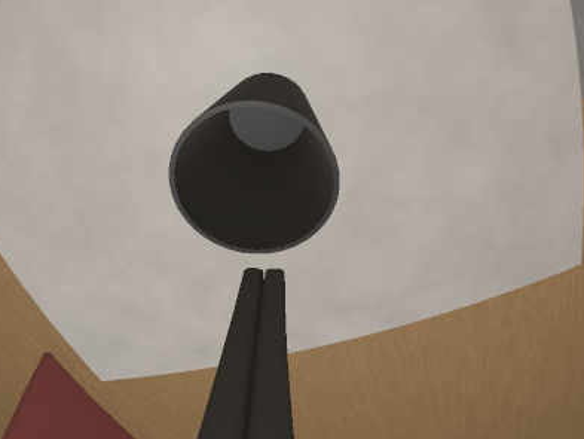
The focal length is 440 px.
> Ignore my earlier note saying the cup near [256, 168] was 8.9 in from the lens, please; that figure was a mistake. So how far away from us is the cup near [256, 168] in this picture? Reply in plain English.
Looks like 12.2 in.
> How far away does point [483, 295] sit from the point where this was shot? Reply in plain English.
I'd say 16.3 in.
